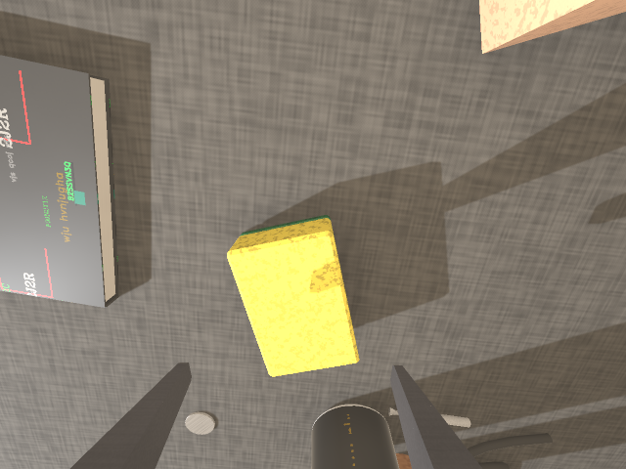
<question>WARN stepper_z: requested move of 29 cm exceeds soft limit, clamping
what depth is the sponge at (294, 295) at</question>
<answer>~15.8 cm</answer>
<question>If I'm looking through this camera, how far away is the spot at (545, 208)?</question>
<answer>~17.5 cm</answer>
